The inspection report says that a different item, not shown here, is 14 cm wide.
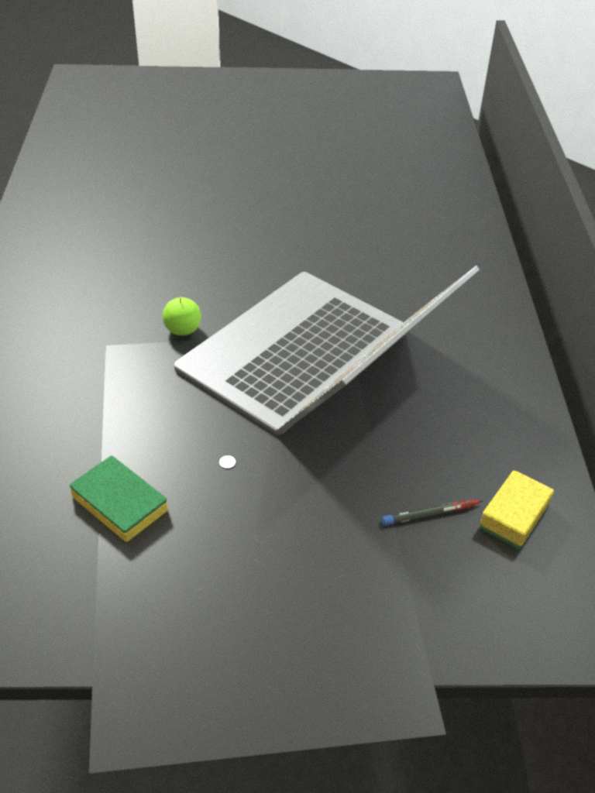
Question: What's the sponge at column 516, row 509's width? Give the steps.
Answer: Depth ≈ 115.5 cm
Opposite edges: (496, 495), (537, 522)
Size in the image = √((537 - 496)² + (522 - 495)²) = 49 px
Focal length ≈ 910 px
True size = depth · size in the image / focal length = 115.5 · 49 / 910 = 6.2 cm
